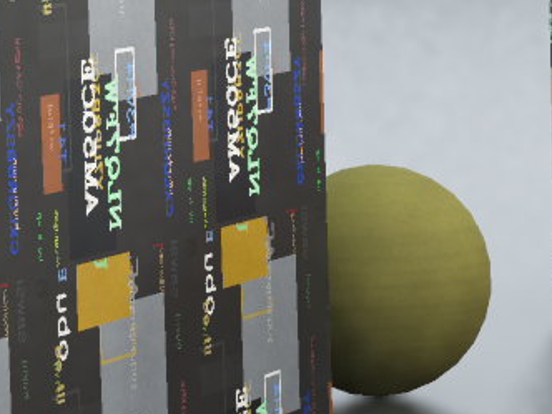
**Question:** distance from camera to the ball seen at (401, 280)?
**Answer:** approx. 74.4 cm

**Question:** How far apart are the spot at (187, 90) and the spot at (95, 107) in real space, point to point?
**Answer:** approx. 3.6 cm

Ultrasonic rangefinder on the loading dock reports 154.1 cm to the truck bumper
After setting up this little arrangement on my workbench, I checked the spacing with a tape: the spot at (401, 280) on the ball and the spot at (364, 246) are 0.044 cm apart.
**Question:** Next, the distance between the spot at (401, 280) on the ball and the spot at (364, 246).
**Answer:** I think there's been a mix-up: it looks like 0.9 cm, not 0.044 cm.

